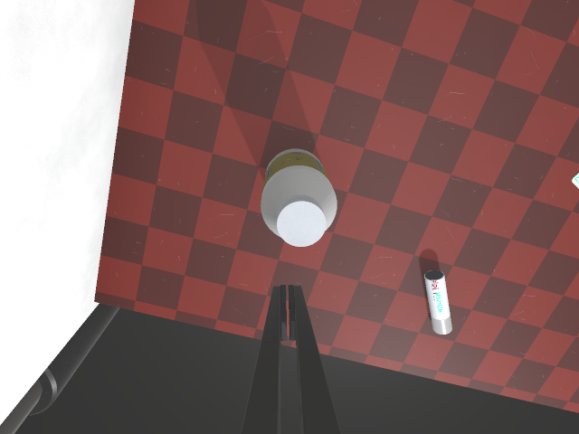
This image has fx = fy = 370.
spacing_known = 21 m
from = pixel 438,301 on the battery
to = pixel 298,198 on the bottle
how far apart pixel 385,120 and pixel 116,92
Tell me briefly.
About 21.9 cm apart.
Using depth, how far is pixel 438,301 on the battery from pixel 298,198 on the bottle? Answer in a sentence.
About 21.2 cm, going by the photo. Is 21 m a typo?
